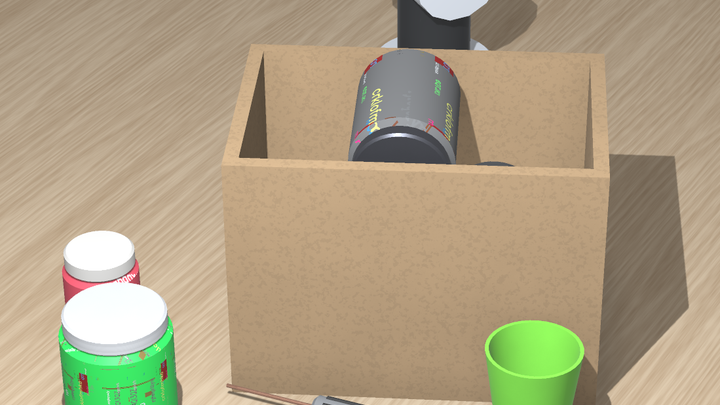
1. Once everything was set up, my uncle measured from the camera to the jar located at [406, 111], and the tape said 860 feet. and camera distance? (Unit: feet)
860 feet can't be right. It looks like about 5.6 feet.
